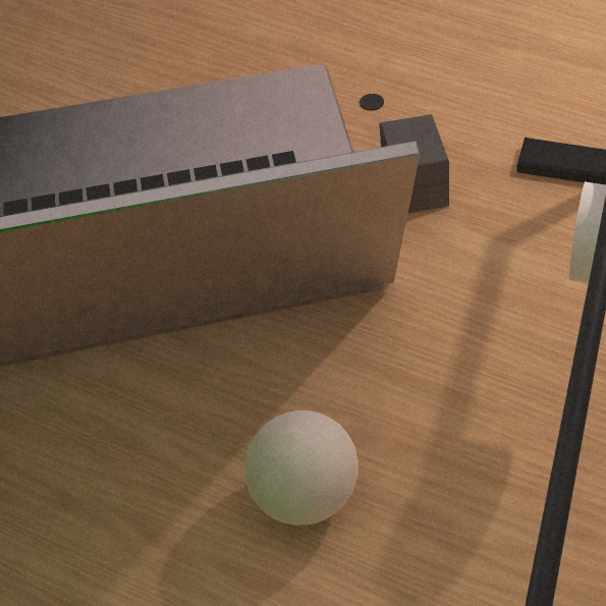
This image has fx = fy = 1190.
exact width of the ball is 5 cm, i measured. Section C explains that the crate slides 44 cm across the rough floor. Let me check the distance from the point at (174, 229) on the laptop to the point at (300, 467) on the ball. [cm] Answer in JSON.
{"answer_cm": 12}
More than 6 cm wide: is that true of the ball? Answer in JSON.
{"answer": false}
